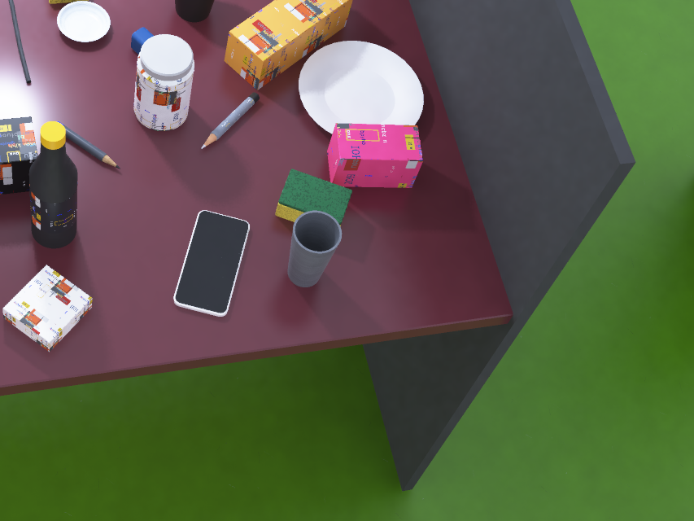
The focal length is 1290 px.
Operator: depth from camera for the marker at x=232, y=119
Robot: 1.87 metres
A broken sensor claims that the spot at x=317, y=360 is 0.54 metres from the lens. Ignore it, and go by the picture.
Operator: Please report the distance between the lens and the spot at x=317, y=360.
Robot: 2.51 metres
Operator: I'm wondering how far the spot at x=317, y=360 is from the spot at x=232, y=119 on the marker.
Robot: 0.77 metres
